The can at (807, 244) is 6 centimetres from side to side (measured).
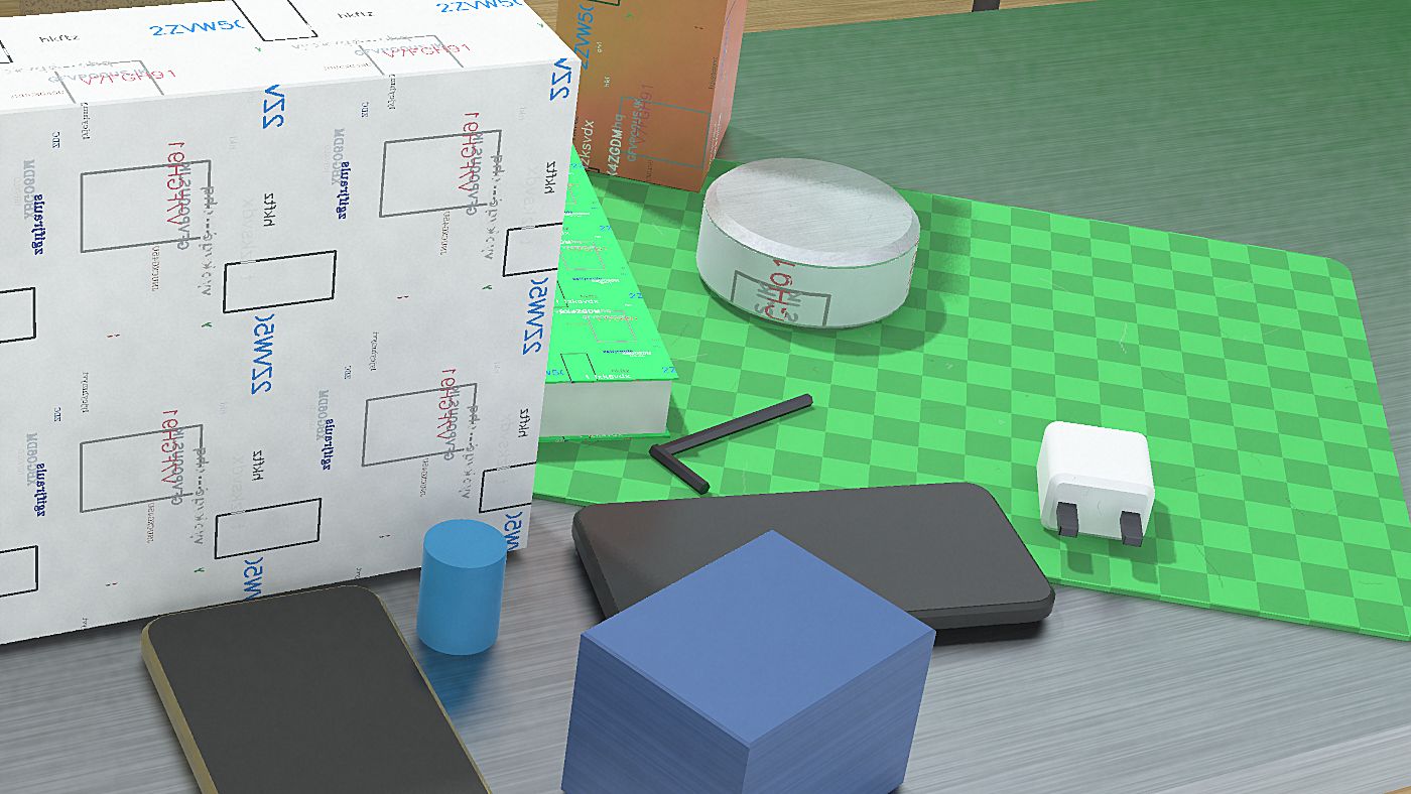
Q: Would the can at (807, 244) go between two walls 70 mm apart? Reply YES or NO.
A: YES.
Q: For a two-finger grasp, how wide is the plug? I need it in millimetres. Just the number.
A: 29
